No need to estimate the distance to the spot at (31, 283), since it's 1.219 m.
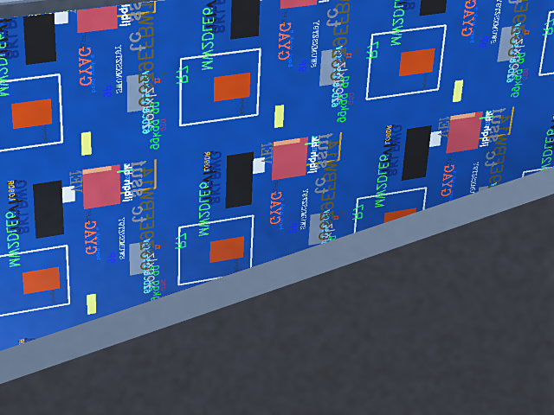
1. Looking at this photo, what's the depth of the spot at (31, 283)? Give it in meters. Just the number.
1.219
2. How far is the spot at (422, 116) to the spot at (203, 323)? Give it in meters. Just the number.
0.412
